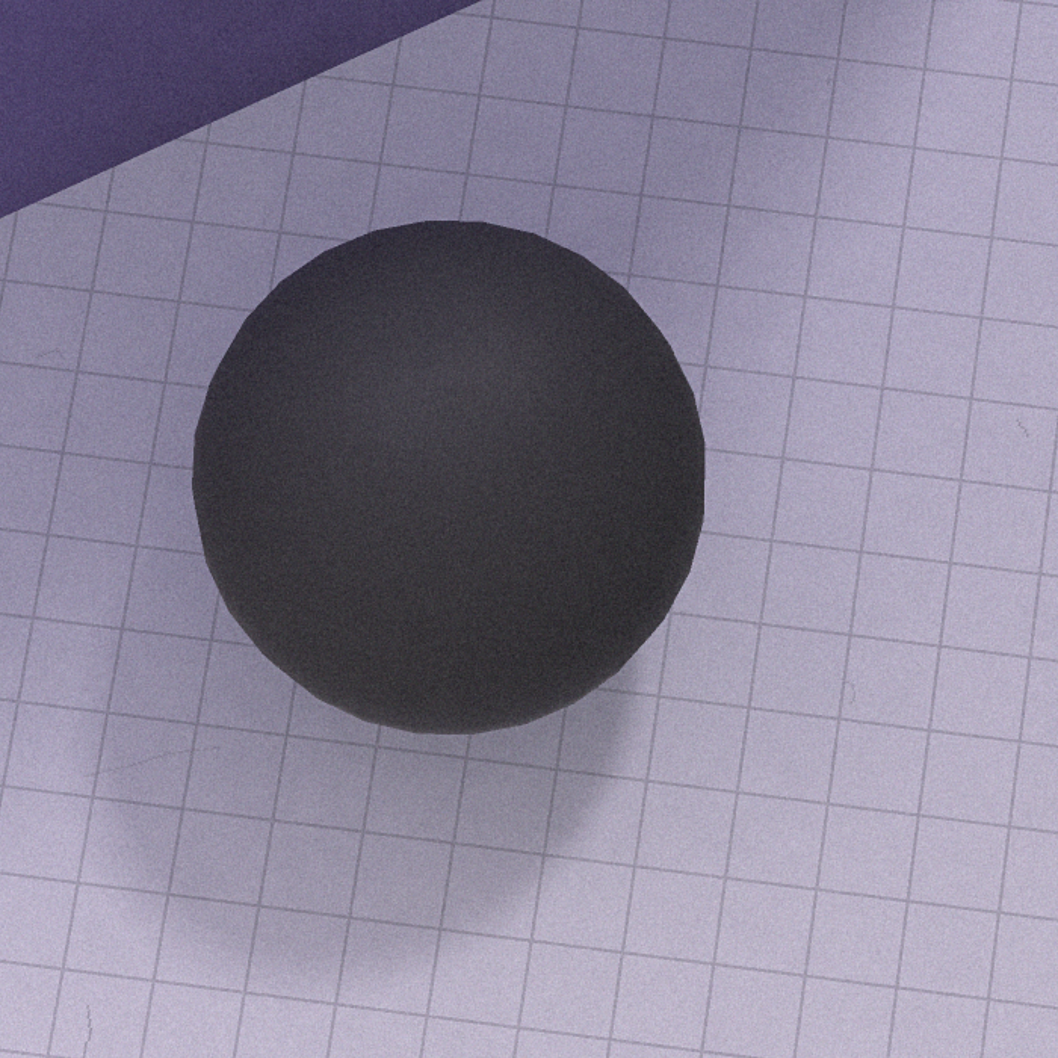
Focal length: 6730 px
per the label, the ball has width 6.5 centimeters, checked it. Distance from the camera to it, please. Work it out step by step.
Real size = 6.5 cm (from the question)
Edge pixels: (192, 477), (703, 477)
Apparent size = 703 - 192 = 511 px
Distance = focal length * real size / apparent size = 6730 * 6.5 / 511 = 85.6 cm
